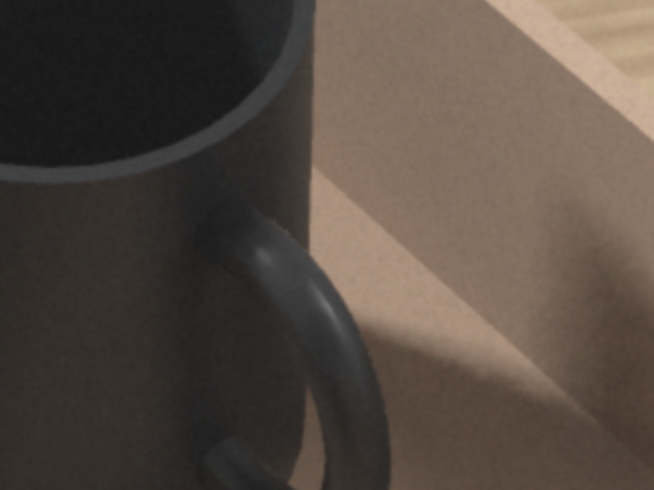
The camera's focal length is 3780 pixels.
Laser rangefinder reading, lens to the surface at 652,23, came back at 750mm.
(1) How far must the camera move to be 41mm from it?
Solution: Going by the figure you gave, it's 709mm.
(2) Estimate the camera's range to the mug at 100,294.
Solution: The depth is 591mm.
